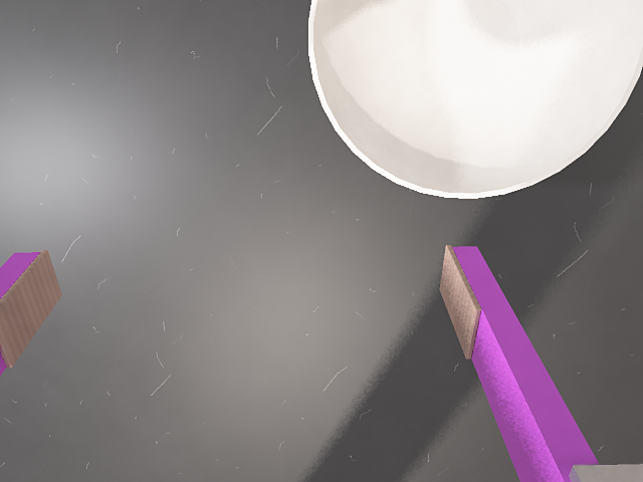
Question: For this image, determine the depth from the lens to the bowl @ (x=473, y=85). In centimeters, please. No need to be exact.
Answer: 33 cm.

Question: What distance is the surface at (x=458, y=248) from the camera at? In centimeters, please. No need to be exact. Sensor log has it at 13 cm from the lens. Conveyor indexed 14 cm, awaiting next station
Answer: 13 cm.

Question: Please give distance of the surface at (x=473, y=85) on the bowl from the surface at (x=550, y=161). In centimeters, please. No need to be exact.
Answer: 7 cm.

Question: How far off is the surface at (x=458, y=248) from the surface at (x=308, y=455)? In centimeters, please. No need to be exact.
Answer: 32 cm.

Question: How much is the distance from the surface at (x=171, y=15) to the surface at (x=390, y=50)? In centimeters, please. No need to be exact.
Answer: 15 cm.

